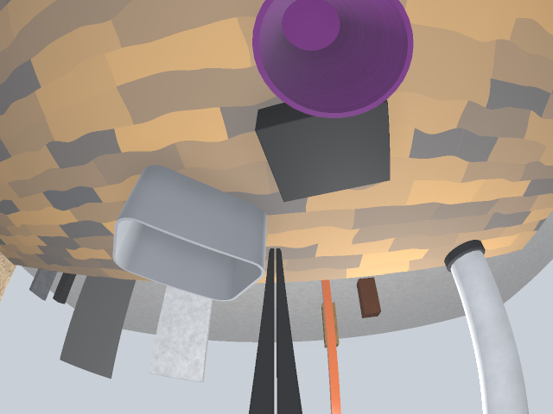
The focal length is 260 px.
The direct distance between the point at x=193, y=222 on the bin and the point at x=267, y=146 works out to 11.2 centimeters.
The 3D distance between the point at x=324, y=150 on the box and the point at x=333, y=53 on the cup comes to 8.3 centimeters.
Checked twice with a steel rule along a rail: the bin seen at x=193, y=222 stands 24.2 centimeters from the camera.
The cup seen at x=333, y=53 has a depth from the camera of 16 centimeters.
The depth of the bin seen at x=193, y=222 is 24.2 centimeters.
